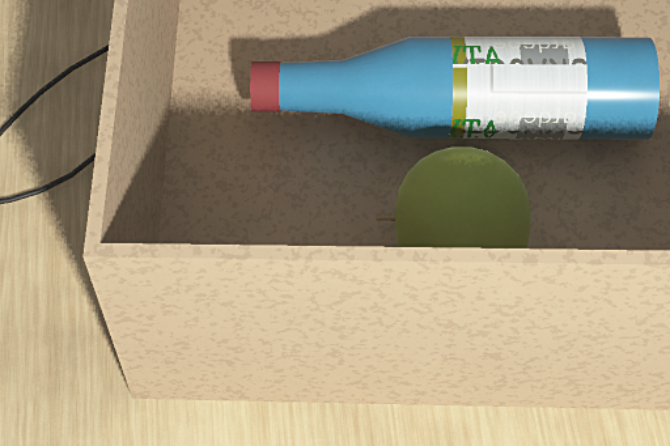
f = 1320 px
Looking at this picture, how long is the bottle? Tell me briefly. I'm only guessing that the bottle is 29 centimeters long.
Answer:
Around 23.1 centimeters, longest side.
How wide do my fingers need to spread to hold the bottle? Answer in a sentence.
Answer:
It measures about 5.8 centimeters.
